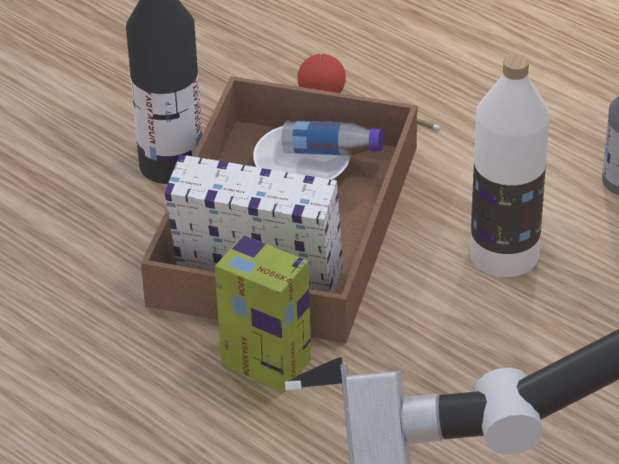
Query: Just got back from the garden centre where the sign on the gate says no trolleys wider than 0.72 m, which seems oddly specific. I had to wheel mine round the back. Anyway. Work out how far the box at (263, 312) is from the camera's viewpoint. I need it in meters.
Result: 2.42
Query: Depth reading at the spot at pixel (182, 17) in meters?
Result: 2.63
